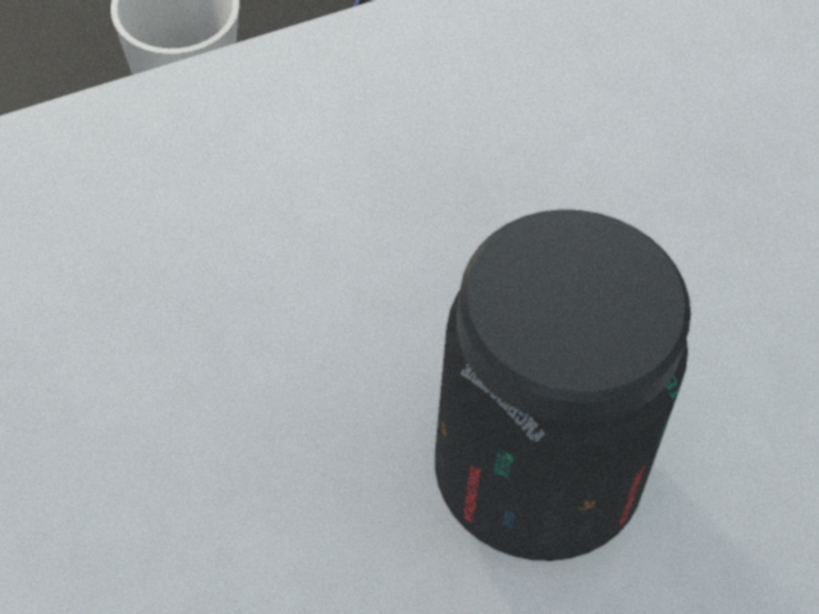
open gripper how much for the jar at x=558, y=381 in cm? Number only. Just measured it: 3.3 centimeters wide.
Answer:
3.3
